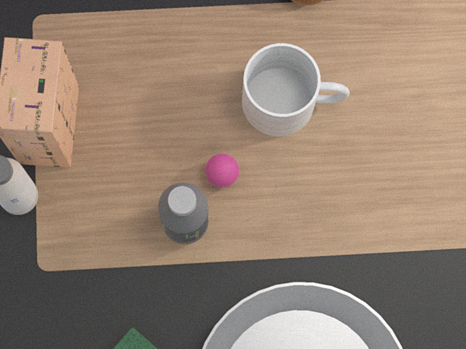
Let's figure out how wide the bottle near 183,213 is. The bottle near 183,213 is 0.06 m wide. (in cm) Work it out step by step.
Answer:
True size = 6.0 cm, as given
No estimate is needed, so the answer is 6.0 cm.
